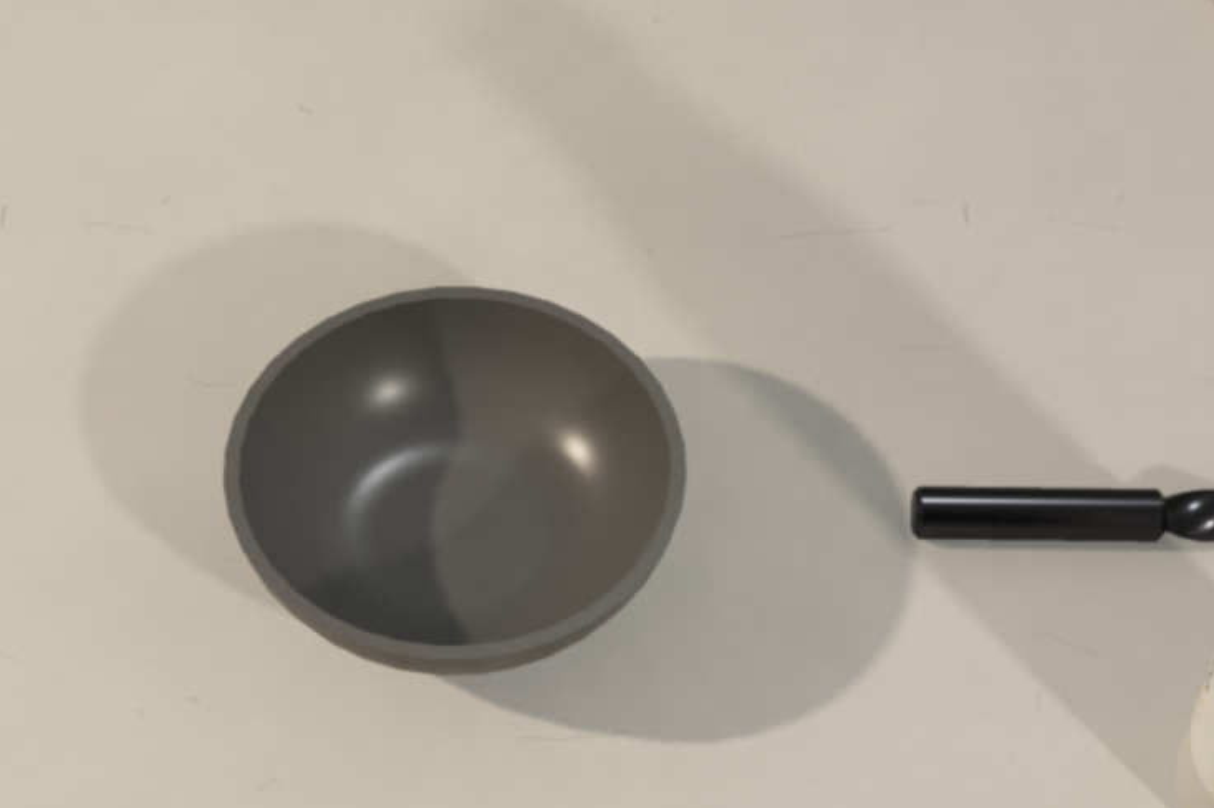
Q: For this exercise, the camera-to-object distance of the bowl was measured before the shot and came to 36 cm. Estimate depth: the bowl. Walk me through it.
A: Distance from the camera ~ 36.0 cm (given)
Answer: 36.0 cm
